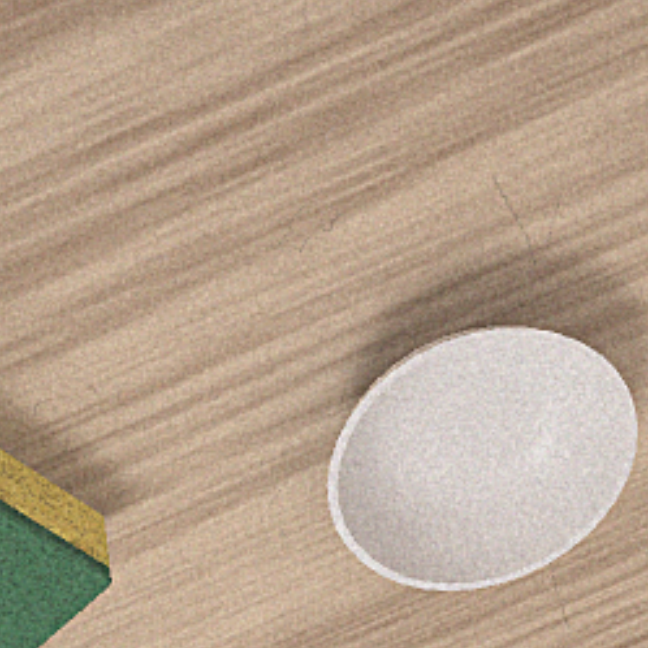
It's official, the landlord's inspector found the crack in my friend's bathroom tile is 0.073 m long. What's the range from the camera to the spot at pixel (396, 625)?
The range from the camera to the spot at pixel (396, 625) is 0.467 m.
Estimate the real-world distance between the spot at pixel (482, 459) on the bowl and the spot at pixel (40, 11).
The direct distance between the spot at pixel (482, 459) on the bowl and the spot at pixel (40, 11) works out to 0.19 m.
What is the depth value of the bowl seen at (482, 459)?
The camera is separated from the bowl seen at (482, 459) by 0.431 m.
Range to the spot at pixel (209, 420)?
Seen from the camera, the spot at pixel (209, 420) lies at a depth of 0.408 m.
